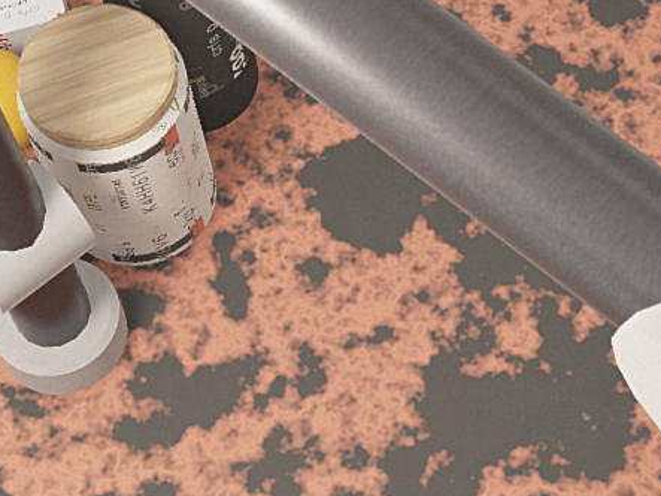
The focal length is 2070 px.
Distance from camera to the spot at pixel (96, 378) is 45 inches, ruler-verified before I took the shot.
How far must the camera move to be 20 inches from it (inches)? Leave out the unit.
25
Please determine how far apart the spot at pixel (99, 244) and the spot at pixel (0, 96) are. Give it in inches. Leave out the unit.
4
